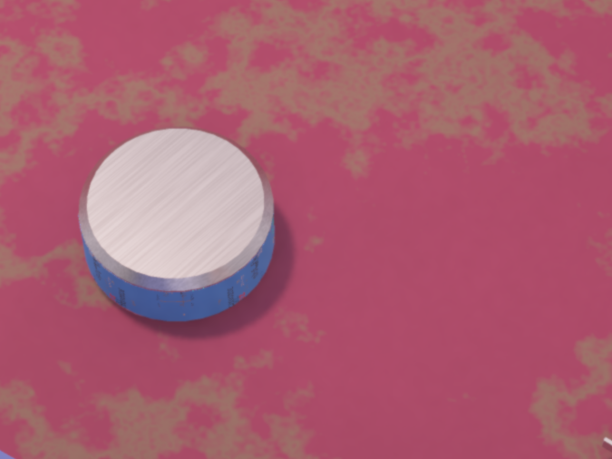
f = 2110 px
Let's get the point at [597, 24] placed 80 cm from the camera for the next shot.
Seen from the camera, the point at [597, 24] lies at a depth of 101 cm.
